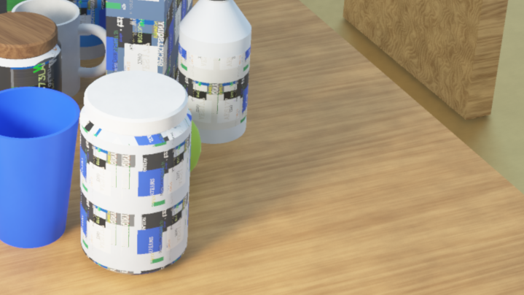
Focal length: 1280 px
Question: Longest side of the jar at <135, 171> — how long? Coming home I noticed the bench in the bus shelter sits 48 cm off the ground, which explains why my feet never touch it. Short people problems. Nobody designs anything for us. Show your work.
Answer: Distance ~ 102.1 cm
Endpoints: (135, 71), (135, 274)
Size in pixels = 274 - 71 = 203 px
Physical size = distance * size in pixels / focal length = 102.1 * 203 / 1280 = 16.2 cm
